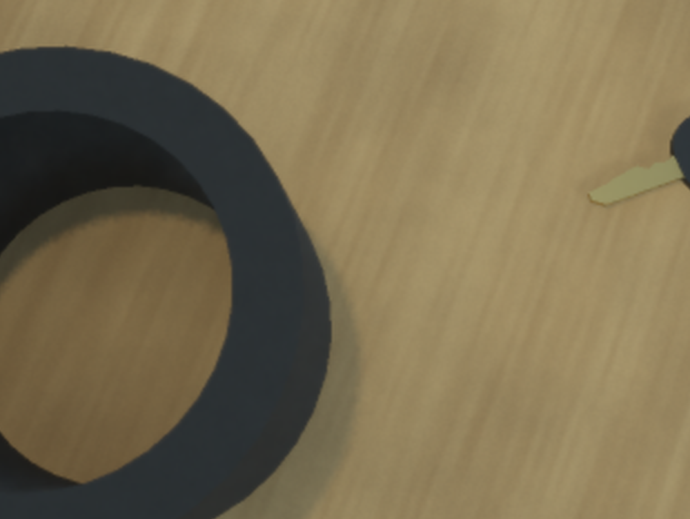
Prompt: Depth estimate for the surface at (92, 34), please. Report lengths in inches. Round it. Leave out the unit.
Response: 9

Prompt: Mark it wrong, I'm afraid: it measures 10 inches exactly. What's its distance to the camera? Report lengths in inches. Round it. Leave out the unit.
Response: 10

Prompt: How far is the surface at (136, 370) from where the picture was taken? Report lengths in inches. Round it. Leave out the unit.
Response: 9

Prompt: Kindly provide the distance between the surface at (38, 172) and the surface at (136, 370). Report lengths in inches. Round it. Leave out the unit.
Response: 2

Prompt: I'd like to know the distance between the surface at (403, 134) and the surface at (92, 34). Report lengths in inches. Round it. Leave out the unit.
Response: 4

